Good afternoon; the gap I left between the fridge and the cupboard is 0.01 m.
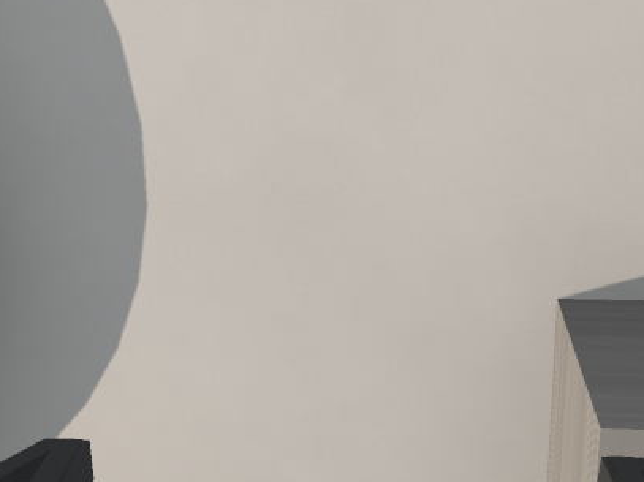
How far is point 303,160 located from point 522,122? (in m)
0.042 m
